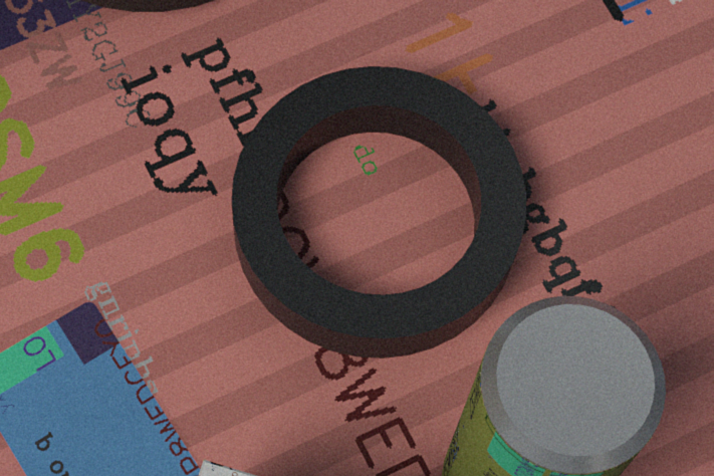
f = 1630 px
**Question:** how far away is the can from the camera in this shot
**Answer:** 461 millimetres

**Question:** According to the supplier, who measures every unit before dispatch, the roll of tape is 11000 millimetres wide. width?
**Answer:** That 11000 millimetres doesn't fit this picture. I'd estimate 108 millimetres.

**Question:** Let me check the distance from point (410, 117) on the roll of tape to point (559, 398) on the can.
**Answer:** 187 millimetres

